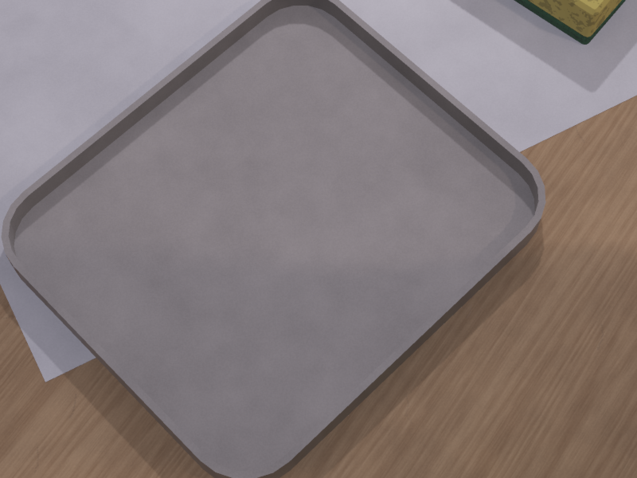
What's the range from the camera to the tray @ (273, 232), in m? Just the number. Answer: 0.617
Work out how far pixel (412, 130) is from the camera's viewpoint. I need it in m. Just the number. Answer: 0.639
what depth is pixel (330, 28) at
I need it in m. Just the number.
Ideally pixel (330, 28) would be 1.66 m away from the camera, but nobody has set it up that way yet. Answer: 0.664
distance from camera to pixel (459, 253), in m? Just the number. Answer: 0.611
